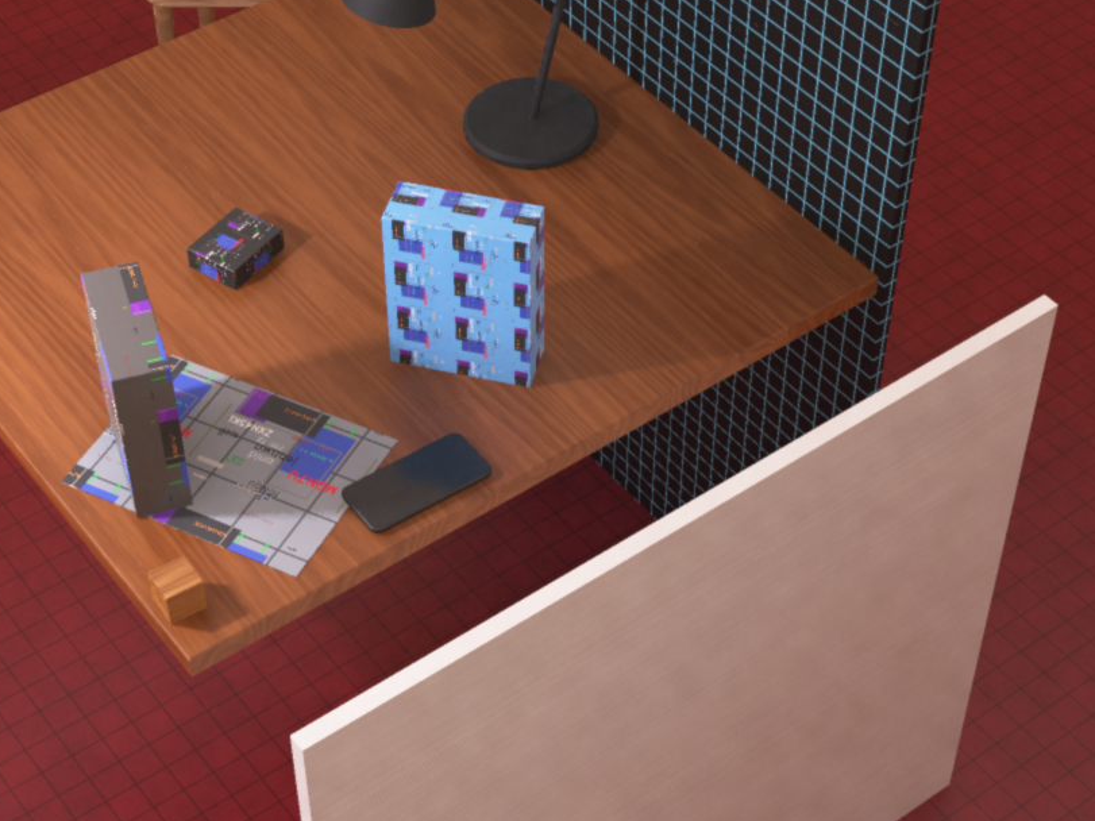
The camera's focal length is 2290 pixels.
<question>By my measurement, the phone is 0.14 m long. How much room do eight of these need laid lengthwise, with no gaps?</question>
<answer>1.12 m</answer>
